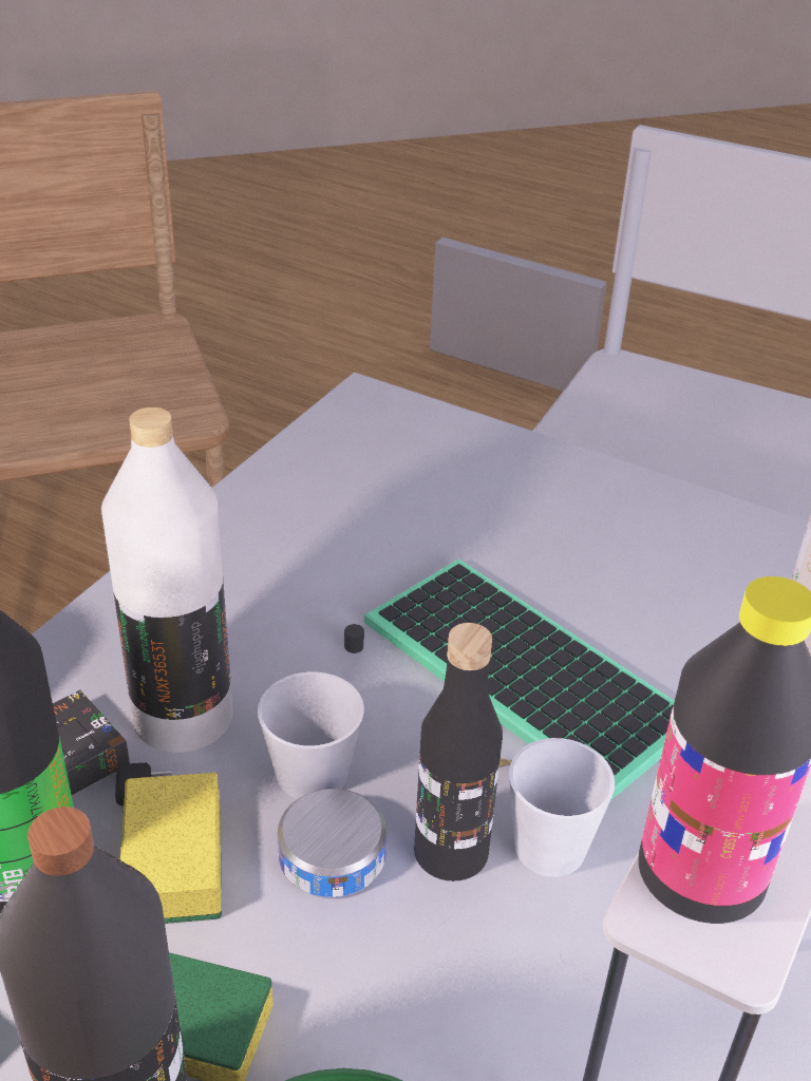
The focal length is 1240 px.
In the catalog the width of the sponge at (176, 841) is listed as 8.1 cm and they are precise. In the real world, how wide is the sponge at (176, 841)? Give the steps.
Physical span ≈ 8.1 cm, as given
There's nothing to calculate: the width is 8.1 cm.
